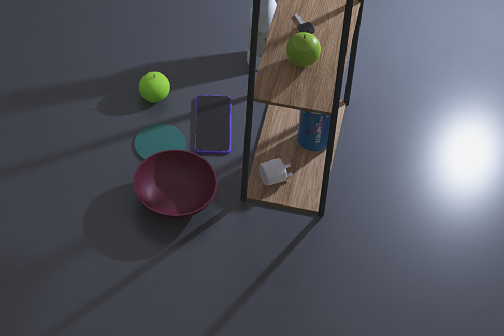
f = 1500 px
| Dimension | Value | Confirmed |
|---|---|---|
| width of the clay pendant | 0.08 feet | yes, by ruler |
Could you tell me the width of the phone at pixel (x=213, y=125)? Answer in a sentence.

I'd put it at 0.2 feet.

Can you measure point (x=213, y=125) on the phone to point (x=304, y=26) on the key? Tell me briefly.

About 1.1 feet.

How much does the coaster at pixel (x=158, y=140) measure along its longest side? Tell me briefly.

close to 0.3 feet

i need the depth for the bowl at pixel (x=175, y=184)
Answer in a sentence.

The depth is 9.5 feet.

